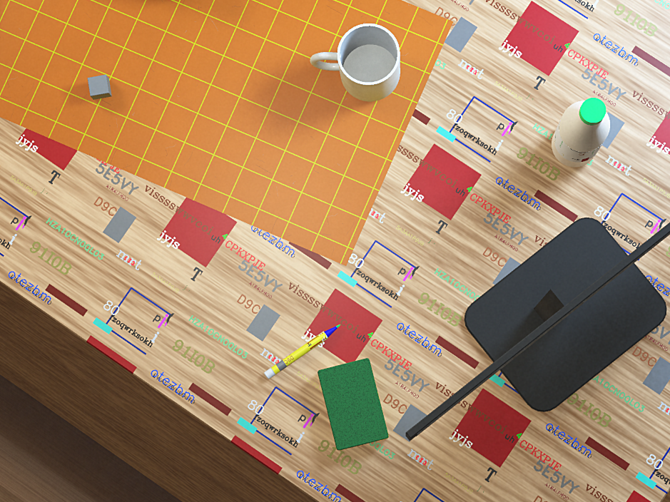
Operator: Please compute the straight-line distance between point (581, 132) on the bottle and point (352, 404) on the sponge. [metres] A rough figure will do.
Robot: The vector from point (581, 132) on the bottle to point (352, 404) on the sponge has a length of 0.4 metres.
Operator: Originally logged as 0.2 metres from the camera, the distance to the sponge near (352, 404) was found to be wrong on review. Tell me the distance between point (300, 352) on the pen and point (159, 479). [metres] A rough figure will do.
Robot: A straight line from point (300, 352) on the pen to point (159, 479) would be 0.9 metres long.
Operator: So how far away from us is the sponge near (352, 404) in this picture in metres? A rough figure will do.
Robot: The camera depth at the sponge near (352, 404) is 2.3 metres.
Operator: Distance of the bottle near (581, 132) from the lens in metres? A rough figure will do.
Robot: The bottle near (581, 132) sits 2.1 metres from the camera.
